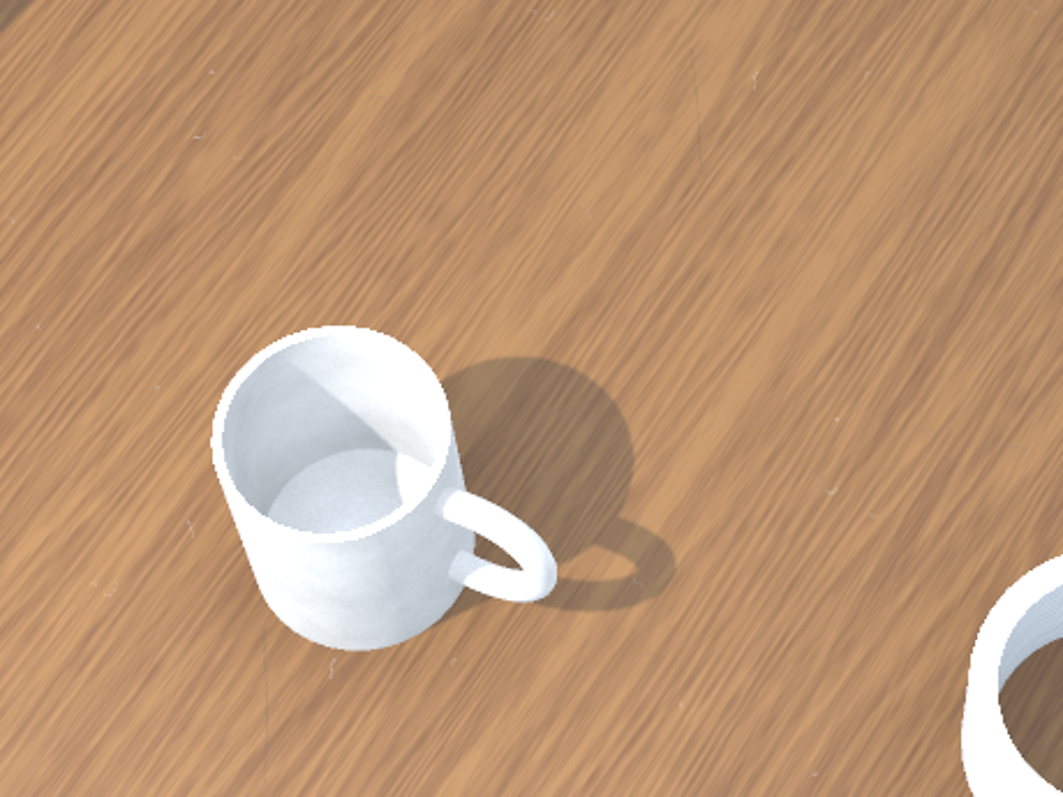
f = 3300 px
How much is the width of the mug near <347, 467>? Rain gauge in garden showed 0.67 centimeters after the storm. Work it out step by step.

Distance from the camera: about 98.9 cm
Opposite edges: (238, 532), (455, 452)
Apparent span = sqrt((455 - 238)^2 + (532 - 452)^2) = 231 px
Real span = distance from the camera * apparent span / focal length = 98.9 * 231 / 3300 = 6.9 cm
